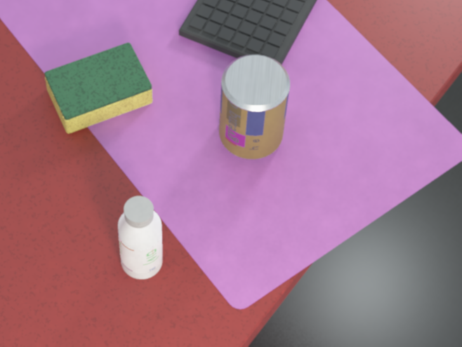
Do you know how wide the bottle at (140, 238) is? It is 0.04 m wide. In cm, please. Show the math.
Real span = 4.0 cm (your figure)
There's nothing to calculate: the width is 4.0 cm.
